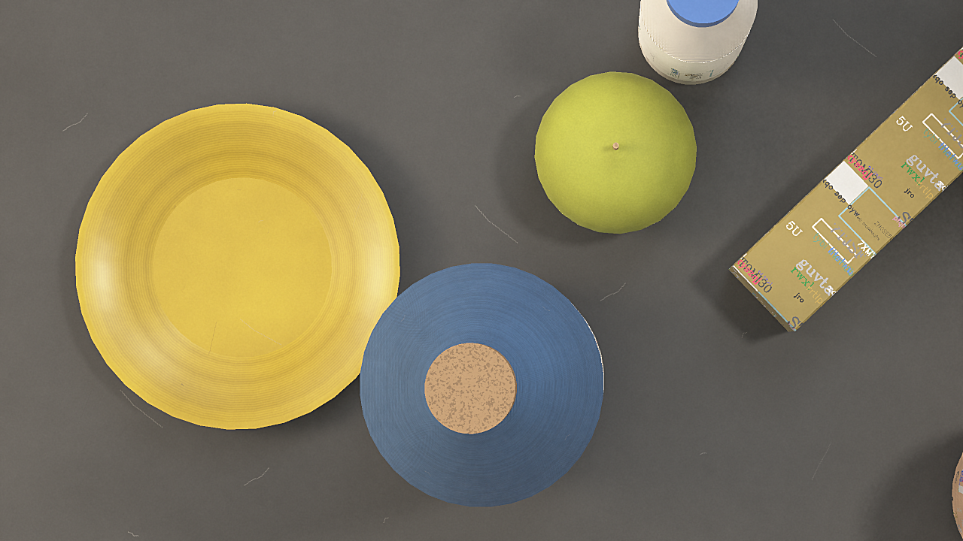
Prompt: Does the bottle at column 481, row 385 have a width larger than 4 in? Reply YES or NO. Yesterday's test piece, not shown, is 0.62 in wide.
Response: NO.

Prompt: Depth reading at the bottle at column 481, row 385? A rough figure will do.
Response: 34 in.

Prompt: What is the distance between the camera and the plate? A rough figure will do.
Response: 46 in.

